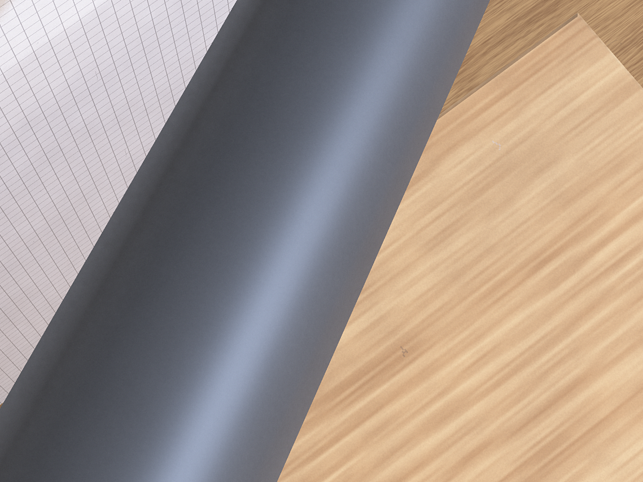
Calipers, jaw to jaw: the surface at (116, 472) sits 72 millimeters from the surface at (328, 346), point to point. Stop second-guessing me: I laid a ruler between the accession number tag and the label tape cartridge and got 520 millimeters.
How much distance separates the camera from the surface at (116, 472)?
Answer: The camera is 344 millimeters from the surface at (116, 472).
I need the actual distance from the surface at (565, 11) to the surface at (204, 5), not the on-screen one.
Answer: I get 738 millimeters.
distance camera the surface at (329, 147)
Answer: Depth: 406 millimeters.
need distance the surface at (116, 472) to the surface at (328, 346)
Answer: 72 millimeters
